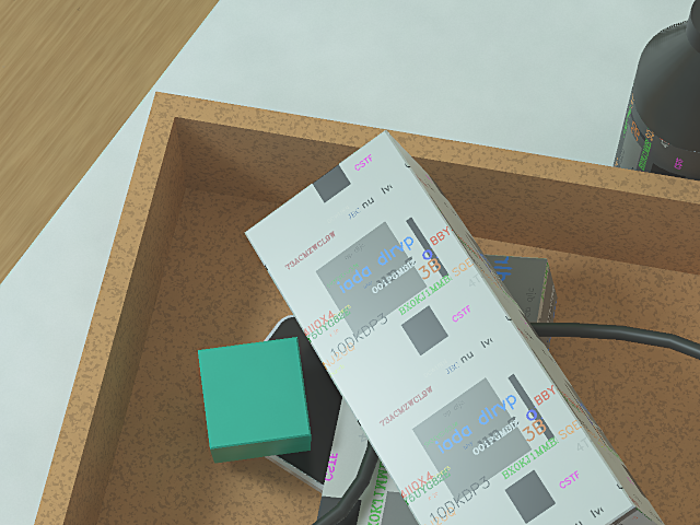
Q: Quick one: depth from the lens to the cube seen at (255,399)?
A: 880 mm
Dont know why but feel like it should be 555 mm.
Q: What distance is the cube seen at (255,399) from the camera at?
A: 880 mm
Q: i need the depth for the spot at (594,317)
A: 963 mm
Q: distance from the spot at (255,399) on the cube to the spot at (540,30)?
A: 293 mm
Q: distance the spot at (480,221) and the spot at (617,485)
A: 238 mm
